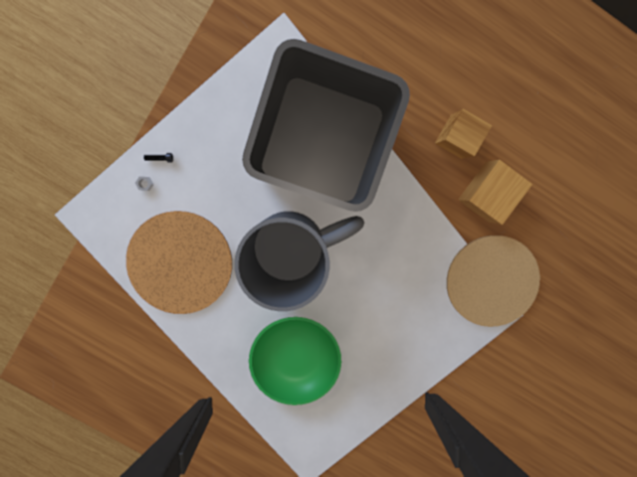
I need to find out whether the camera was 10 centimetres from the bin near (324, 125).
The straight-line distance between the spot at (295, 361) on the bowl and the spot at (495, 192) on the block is 25 centimetres.
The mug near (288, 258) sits 37 centimetres from the camera.
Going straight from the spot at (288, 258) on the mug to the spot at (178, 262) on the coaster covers 10 centimetres.
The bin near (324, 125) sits 36 centimetres from the camera.
